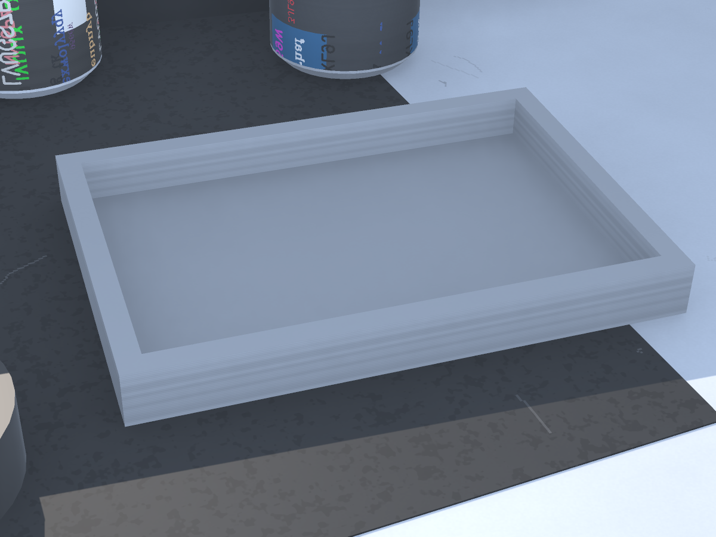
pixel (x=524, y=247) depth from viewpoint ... 0.36 metres
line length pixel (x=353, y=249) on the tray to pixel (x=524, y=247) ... 0.05 metres
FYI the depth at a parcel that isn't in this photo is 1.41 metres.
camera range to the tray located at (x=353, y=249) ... 0.36 metres
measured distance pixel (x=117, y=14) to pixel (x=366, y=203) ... 0.16 metres
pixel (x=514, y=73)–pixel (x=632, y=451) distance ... 0.19 metres
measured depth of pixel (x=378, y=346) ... 0.32 metres
